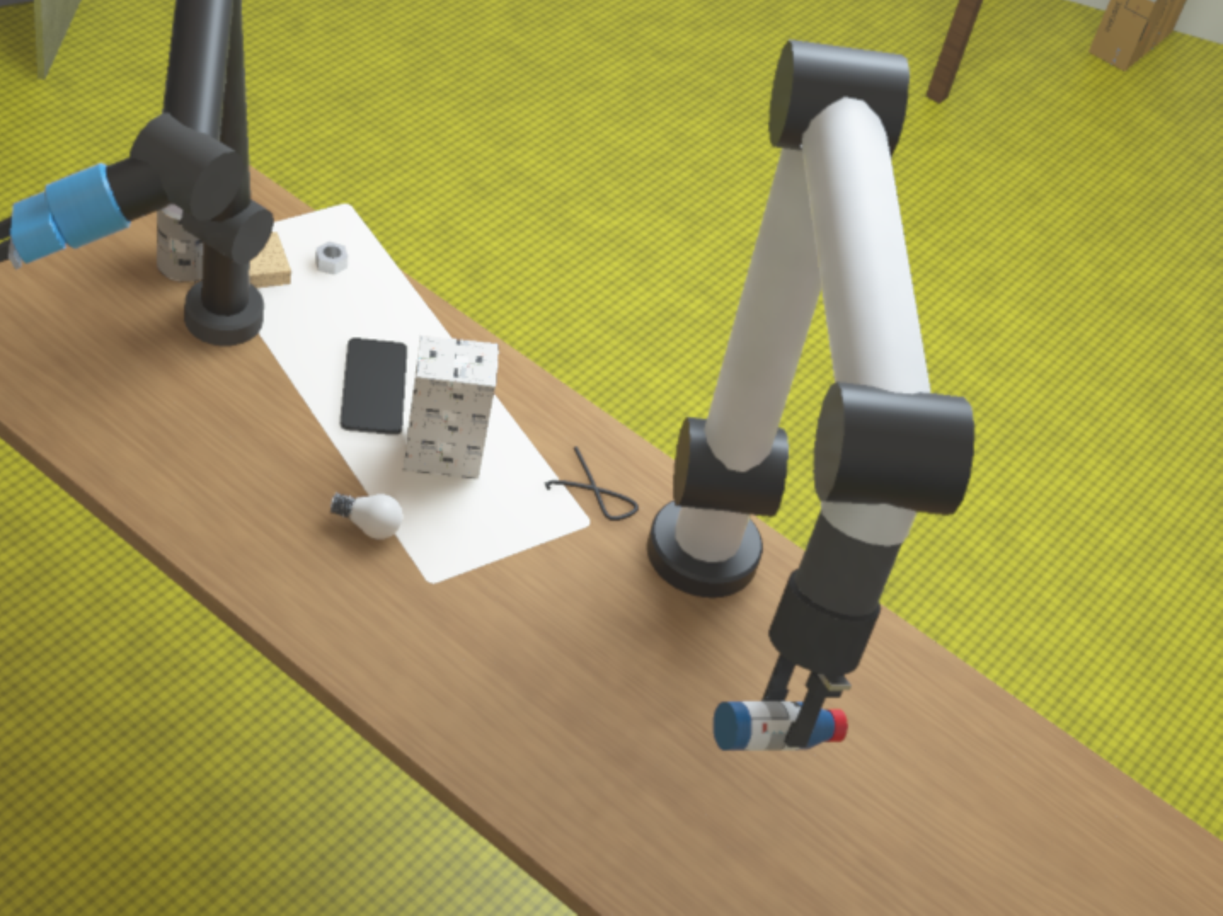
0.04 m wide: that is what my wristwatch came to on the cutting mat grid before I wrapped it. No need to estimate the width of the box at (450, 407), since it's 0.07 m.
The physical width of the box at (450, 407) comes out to 0.07 m.
